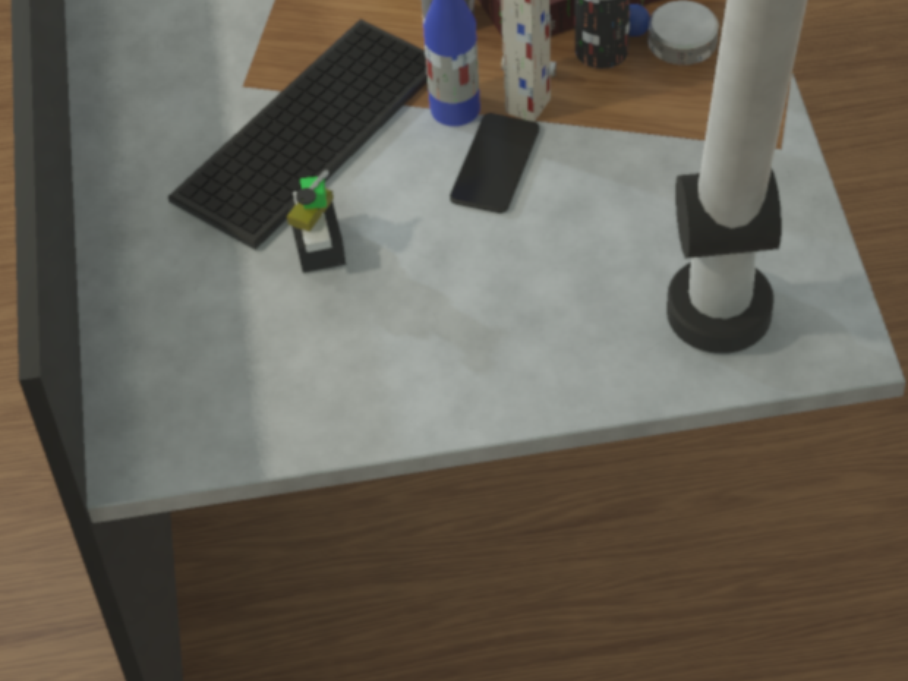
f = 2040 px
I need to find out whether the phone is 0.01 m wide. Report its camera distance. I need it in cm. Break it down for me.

Physical span: about 7.1 cm
Endpoints: (467, 152), (522, 174)
Apparent span = sqrt((522 - 467)^2 + (174 - 152)^2) = 59 px
Depth = focal length * physical span / apparent span = 2040 * 7.1 / 59 = 245.5 cm
